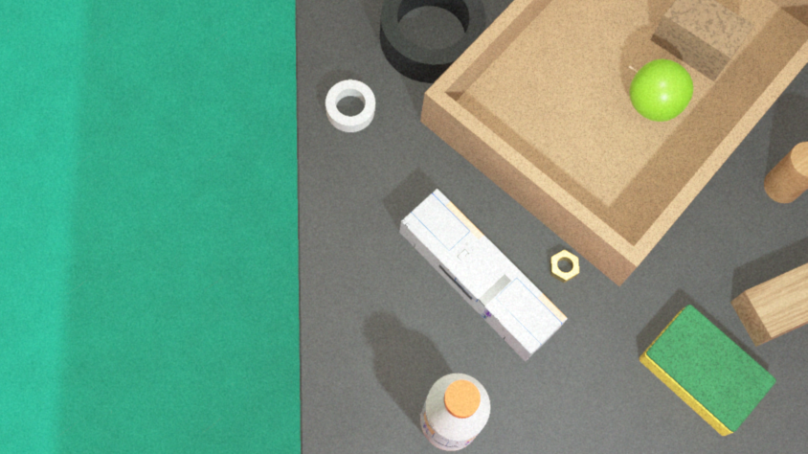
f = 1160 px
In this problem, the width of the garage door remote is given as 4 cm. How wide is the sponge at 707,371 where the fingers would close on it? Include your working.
Distance ≈ 107.8 cm
Opposite edges: (682, 399), (733, 342)
Span in pixels = √((733 − 682)² + (399 − 342)²) = 76 px
Actual span = distance × span in pixels ÷ focal length = 107.8 × 76 ÷ 1160 = 7.1 cm
